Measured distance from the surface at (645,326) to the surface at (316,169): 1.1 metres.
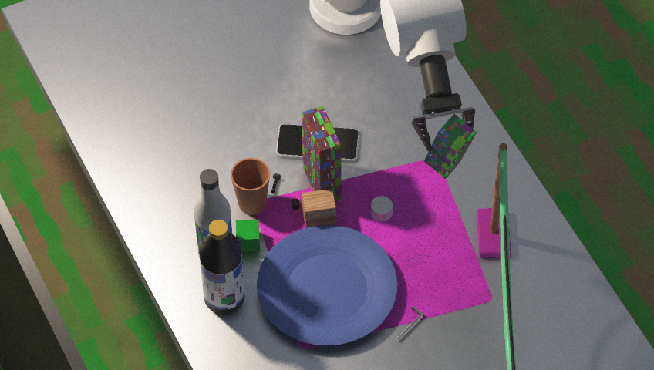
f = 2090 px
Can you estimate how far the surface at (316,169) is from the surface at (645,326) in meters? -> 1.1
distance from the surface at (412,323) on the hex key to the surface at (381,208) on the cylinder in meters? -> 0.2
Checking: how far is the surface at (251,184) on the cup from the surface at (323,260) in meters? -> 0.2
